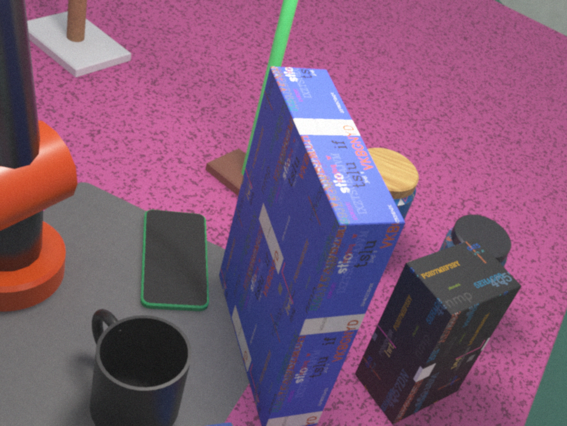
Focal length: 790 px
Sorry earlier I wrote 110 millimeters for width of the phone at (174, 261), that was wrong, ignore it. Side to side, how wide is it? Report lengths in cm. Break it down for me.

Depth: about 84.5 cm
Endpoints: (142, 259), (207, 261)
Size in pixels = sqrt((207 - 142)^2 + (261 - 259)^2) = 65 px
True size = depth * size in pixels / focal length = 84.5 * 65 / 790 = 7.0 cm
